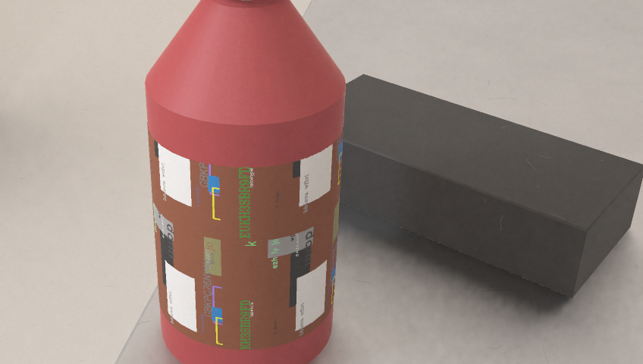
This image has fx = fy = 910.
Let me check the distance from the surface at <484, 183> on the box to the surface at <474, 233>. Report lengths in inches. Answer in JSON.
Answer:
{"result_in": 1}
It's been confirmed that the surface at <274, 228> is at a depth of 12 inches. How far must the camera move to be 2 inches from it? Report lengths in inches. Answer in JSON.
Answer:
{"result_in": 10}
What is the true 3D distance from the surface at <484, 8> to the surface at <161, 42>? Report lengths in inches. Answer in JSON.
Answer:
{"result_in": 74}
